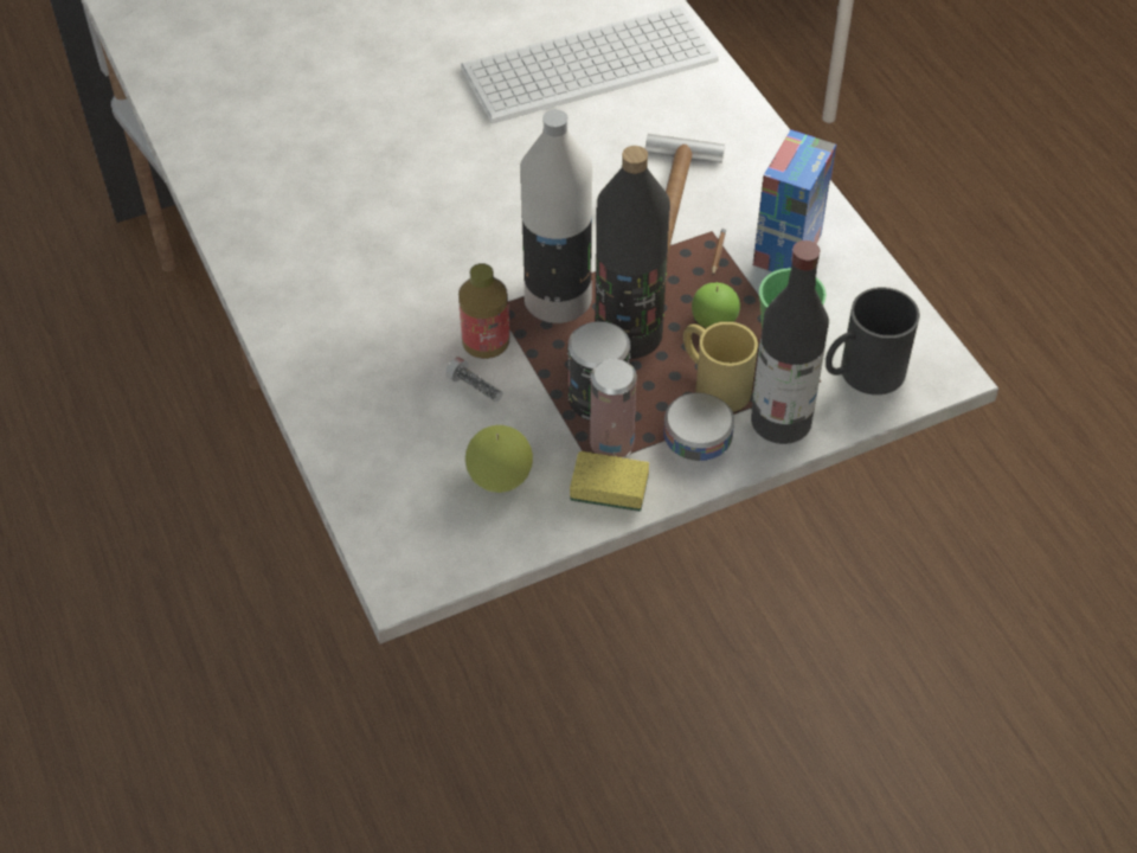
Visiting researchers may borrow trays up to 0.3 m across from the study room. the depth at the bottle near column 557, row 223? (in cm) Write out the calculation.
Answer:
Real span: about 8.5 cm
Opposite edges: (521, 216), (591, 216)
Apparent span = 591 - 521 = 70 px
Focal length: about 1720 px
Distance from the camera = focal length * real span / apparent span = 1720 * 8.5 / 70 = 208.9 cm
